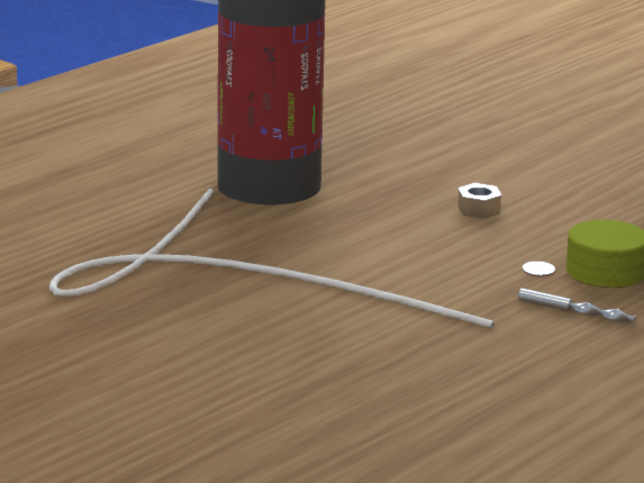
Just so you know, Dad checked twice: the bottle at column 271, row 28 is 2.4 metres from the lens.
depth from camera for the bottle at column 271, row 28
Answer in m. 2.4
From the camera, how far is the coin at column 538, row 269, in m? 2.33
